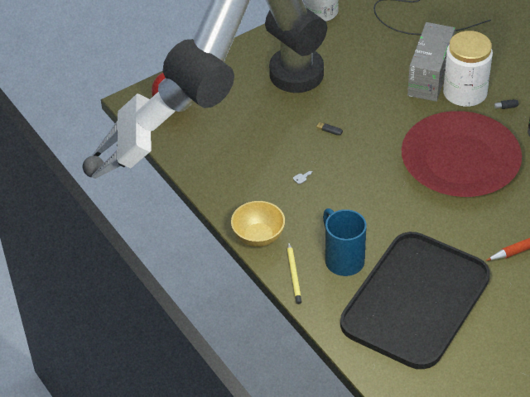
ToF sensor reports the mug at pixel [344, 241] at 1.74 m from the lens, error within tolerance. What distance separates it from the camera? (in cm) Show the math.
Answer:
Depth ~ 174.0 cm (as stated)
So the depth is 174.0 cm.
